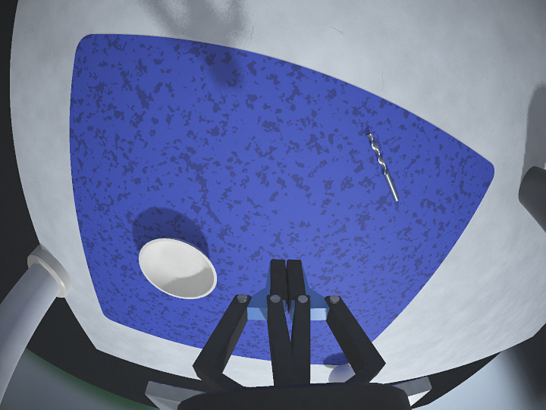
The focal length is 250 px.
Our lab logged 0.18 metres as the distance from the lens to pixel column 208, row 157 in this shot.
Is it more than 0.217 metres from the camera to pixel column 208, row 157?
Nope
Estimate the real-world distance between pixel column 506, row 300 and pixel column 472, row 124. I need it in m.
I get 0.42 metres.
